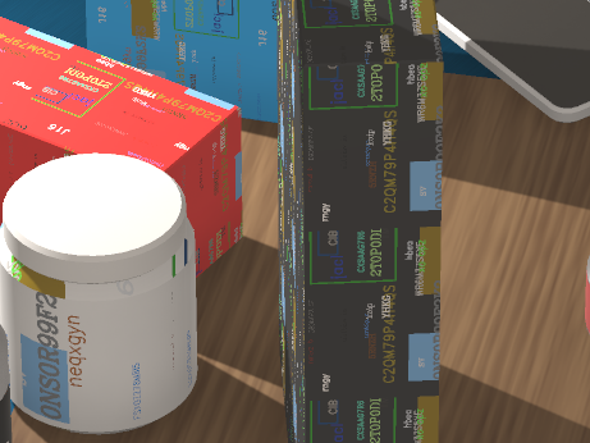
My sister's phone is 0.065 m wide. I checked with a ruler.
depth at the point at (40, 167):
2.49 m
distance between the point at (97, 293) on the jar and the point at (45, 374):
0.05 m
